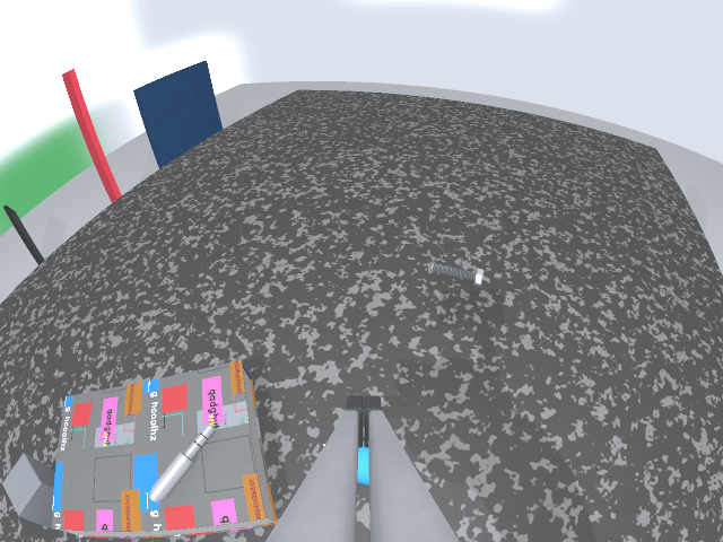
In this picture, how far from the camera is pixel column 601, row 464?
0.205 m
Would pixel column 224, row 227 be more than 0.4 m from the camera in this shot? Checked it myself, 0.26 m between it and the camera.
no
